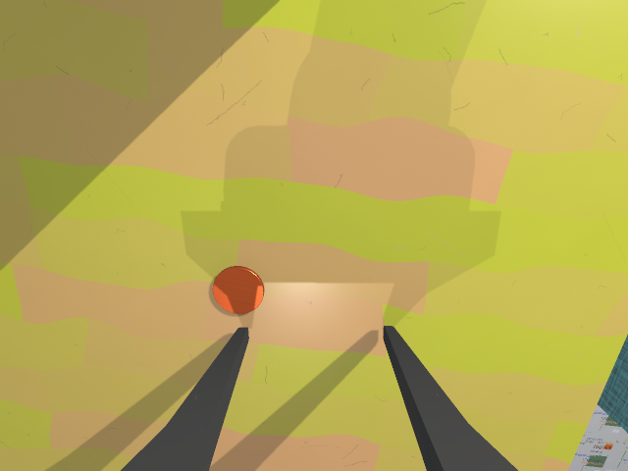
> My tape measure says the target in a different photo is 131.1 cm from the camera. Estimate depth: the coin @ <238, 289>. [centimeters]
13.8 cm
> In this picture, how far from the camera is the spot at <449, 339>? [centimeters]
14.5 cm
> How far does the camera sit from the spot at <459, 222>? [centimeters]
13 cm
